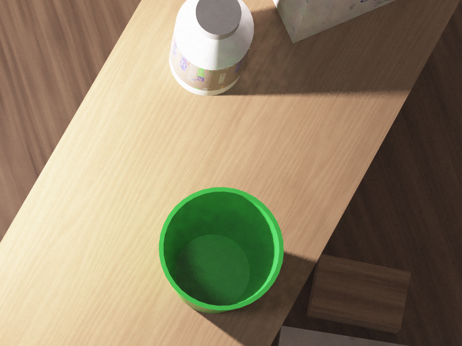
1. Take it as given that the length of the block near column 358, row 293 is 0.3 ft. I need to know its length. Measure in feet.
0.3
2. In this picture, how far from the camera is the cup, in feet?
6.7
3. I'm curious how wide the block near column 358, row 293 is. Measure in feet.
0.2
